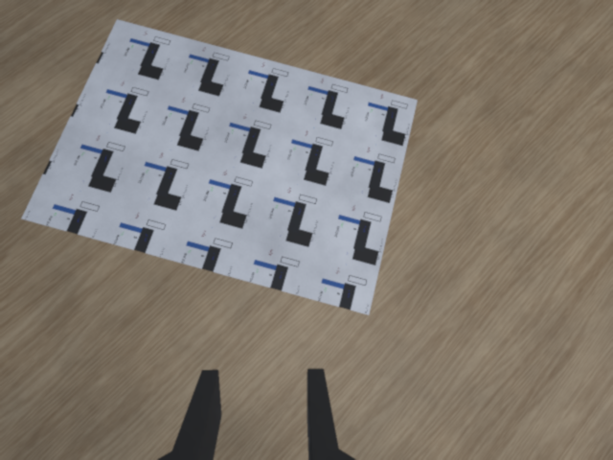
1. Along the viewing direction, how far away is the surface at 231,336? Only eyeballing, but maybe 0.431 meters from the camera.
Somewhere near 0.39 meters.
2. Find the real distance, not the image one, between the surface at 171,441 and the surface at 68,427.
It's about 0.076 meters.
